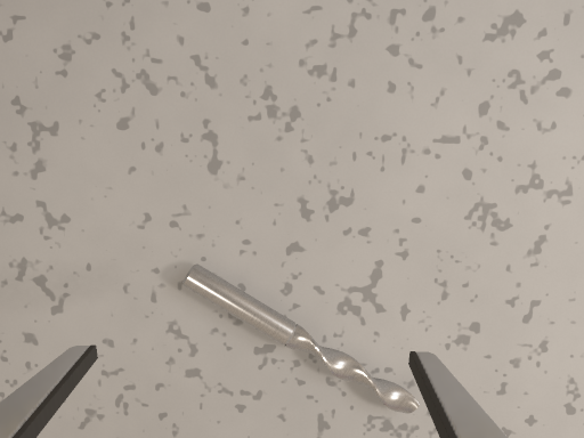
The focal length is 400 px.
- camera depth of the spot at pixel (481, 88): 18 cm
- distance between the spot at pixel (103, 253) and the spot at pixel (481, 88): 19 cm
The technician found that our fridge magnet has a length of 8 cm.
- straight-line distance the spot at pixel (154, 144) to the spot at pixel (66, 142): 4 cm
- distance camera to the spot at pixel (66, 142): 18 cm
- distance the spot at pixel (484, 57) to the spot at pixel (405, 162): 6 cm
